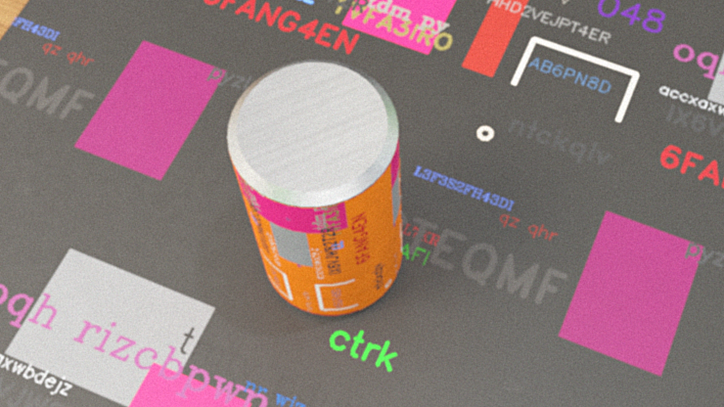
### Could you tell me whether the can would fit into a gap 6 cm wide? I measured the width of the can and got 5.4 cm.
Yes

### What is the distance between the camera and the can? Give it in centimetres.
About 34.9 cm

